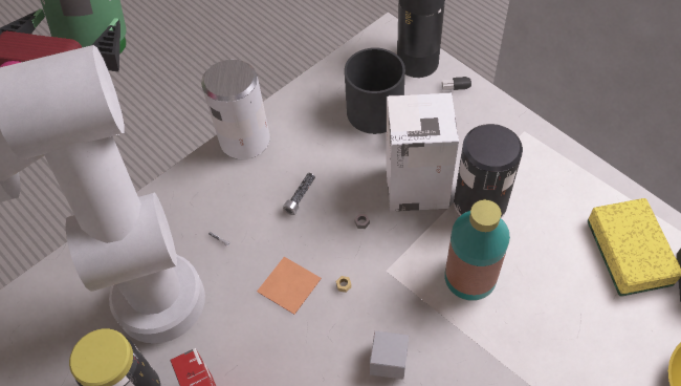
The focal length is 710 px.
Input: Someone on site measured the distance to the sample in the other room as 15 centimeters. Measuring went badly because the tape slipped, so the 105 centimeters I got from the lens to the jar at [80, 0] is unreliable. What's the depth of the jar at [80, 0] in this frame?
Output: Roughly 81 centimeters from the viewpoint.
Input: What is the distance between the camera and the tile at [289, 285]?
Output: That's 83 centimeters.
